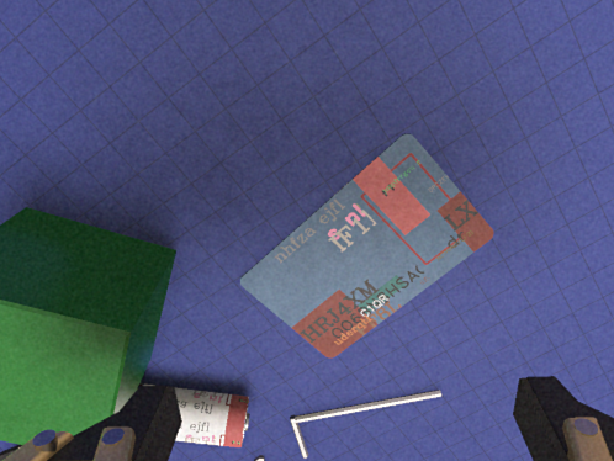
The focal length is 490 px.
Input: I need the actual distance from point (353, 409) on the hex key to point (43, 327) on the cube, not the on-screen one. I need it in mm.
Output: 134 millimetres
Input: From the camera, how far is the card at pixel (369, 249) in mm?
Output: 184 millimetres
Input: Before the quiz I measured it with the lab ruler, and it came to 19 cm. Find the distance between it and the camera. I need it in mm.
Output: 190 millimetres
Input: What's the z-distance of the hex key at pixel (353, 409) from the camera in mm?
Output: 222 millimetres
